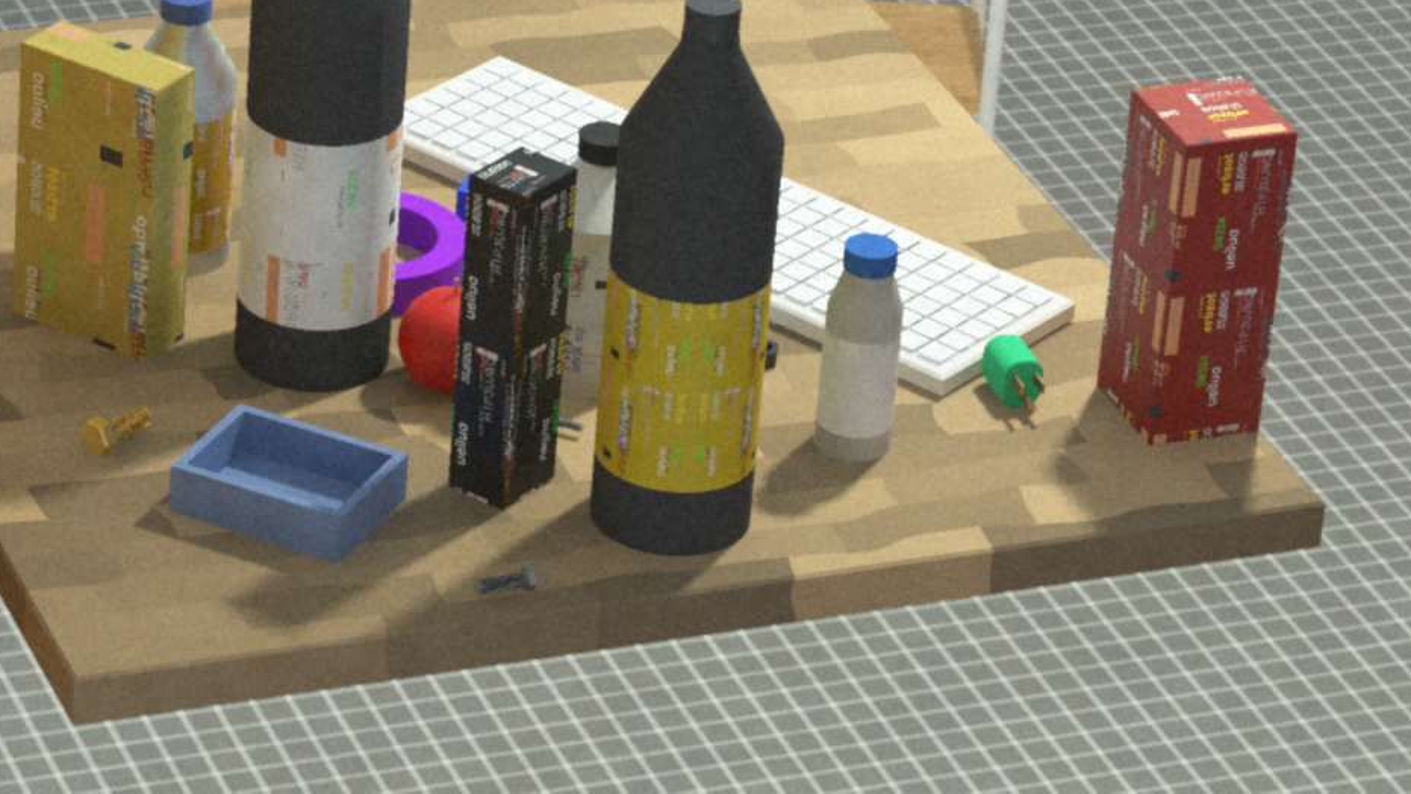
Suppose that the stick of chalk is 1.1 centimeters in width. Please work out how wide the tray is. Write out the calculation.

Distance from the camera: about 354.8 cm
Opposite edges: (186, 452), (389, 513)
Size in pixels = sqrt((389 - 186)^2 + (513 - 452)^2) = 212 px
Focal length: about 6570 px
Actual size = distance from the camera * size in pixels / focal length = 354.8 * 212 / 6570 = 11.4 cm
